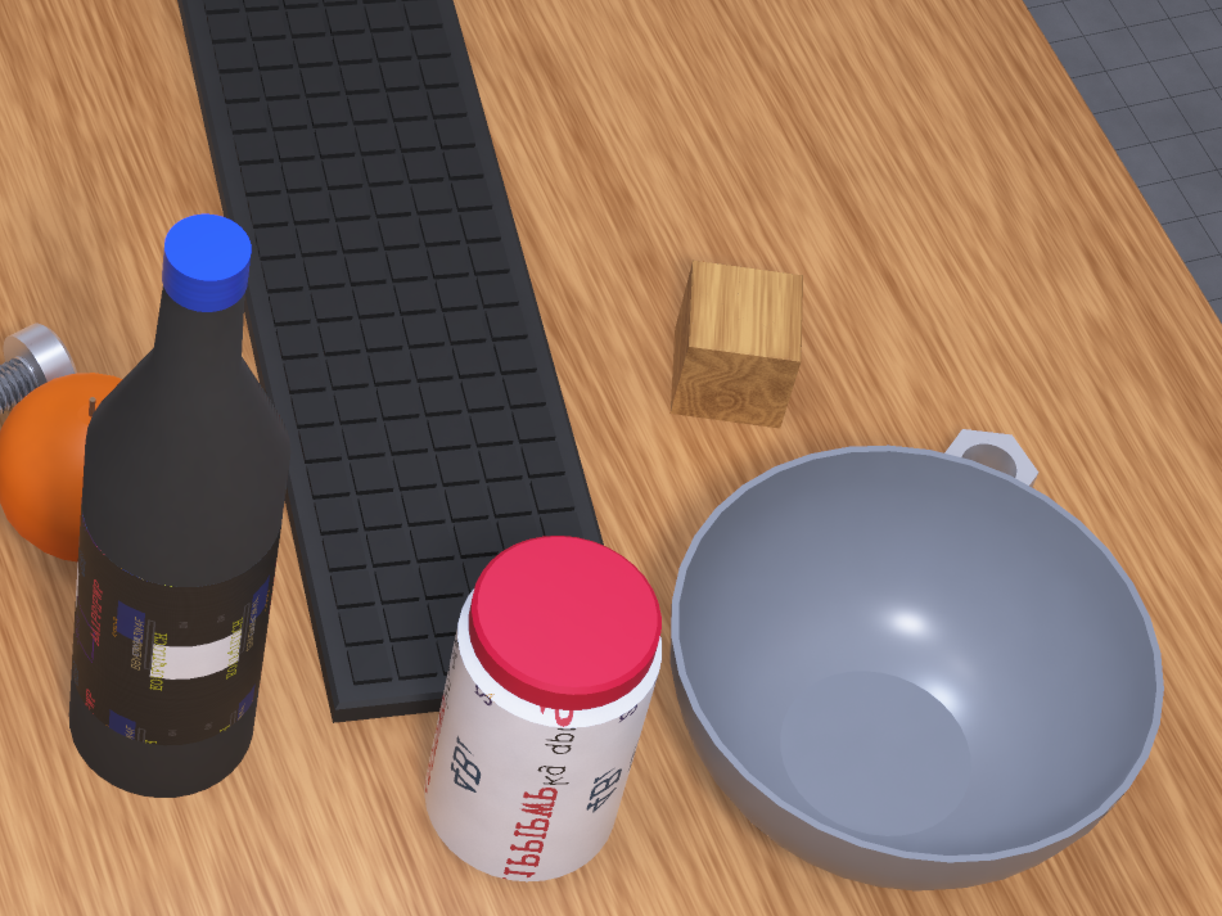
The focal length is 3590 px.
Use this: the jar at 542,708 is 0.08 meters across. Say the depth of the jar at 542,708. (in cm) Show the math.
Actual span = 8.0 cm (given)
Endpoints: (447, 684), (640, 733)
Apparent span = √((640 - 447)² + (733 - 684)²) = 199 px
Depth = focal length × actual span / apparent span = 3590 × 8.0 / 199 = 144.3 cm
